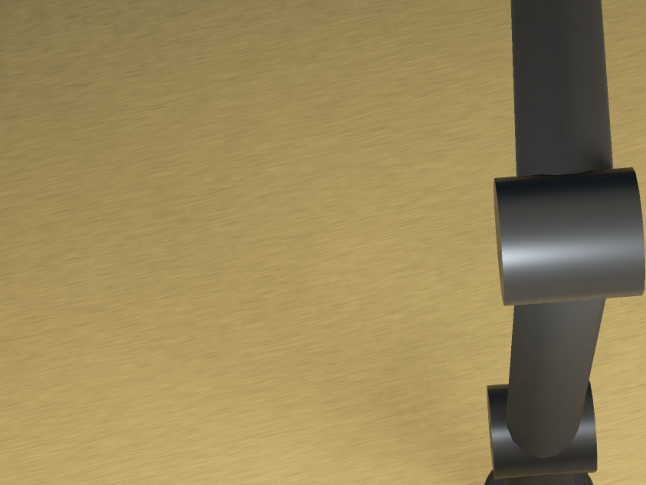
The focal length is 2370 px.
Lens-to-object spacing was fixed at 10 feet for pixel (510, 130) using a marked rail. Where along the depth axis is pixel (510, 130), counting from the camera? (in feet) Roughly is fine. 10 feet
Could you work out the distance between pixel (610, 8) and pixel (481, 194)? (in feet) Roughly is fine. 1 foot
